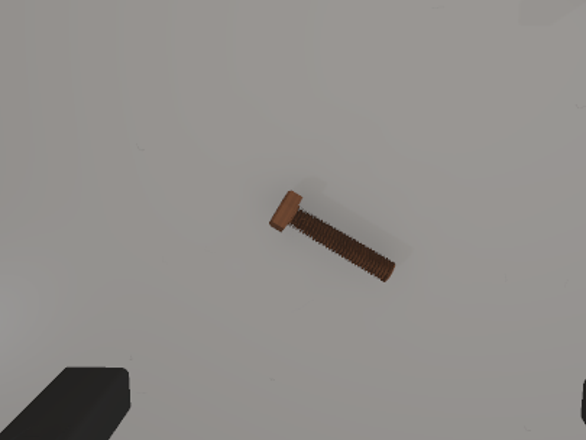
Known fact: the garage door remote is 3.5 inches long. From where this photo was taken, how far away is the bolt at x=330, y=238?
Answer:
~7.8 inches
